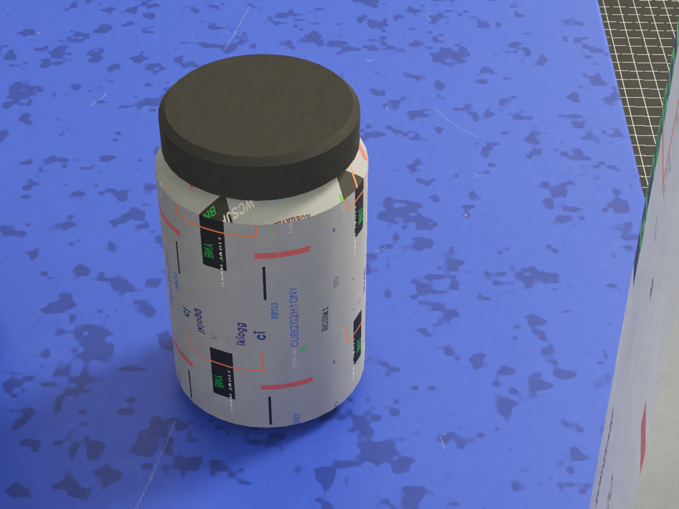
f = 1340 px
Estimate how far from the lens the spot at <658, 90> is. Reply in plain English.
183.1 cm or so.

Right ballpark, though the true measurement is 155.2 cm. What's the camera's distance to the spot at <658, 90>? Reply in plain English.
155.2 cm from the camera.

